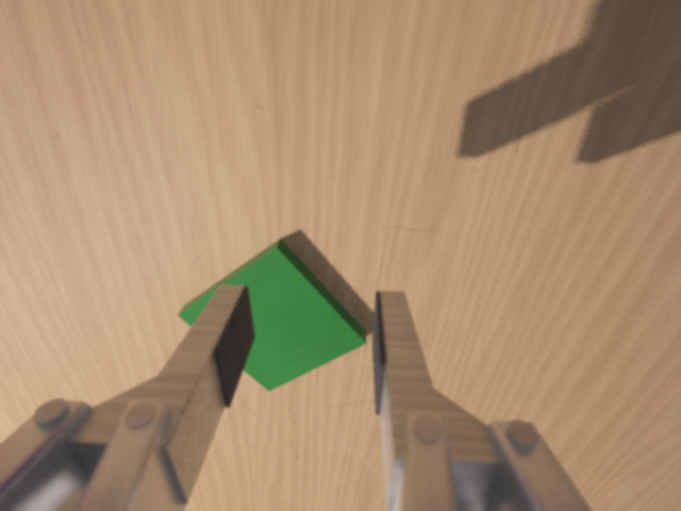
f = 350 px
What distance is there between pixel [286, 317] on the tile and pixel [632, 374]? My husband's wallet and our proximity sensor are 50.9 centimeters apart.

A string stretched from pixel [286, 317] on the tile to pixel [632, 374] would measure 18.5 centimeters.

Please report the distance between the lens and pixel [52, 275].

The z-distance from the camera to pixel [52, 275] is 17.8 centimeters.

